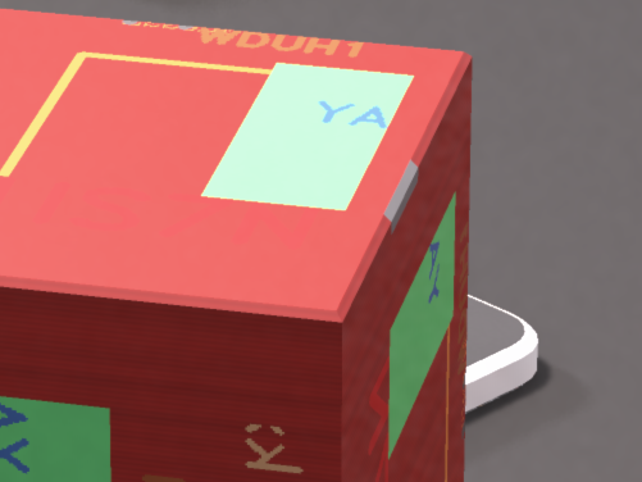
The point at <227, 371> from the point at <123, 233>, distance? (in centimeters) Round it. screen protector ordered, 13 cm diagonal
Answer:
2
